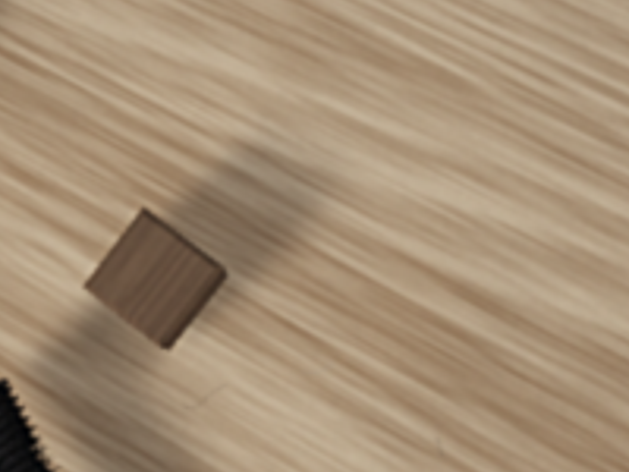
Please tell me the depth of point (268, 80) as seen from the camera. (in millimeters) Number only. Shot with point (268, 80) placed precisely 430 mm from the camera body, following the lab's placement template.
430
